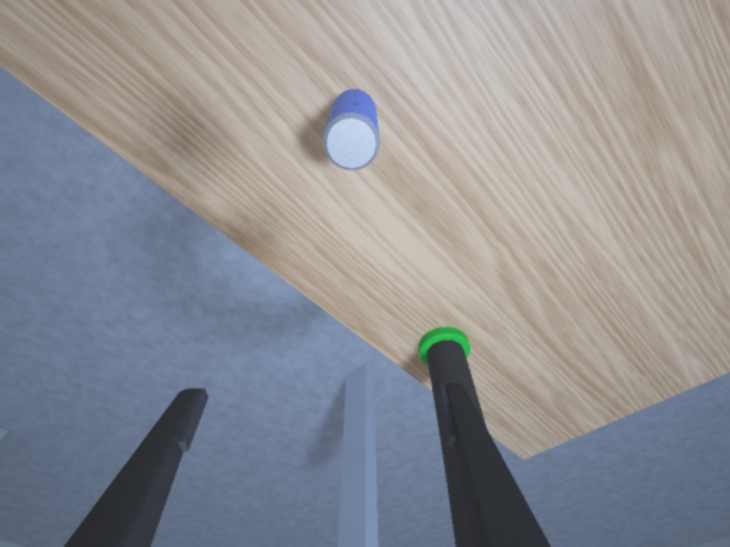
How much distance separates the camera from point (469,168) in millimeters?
It's about 504 mm away.
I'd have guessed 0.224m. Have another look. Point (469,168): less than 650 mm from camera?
Yep
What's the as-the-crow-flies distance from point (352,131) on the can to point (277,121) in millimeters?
Around 167 mm.
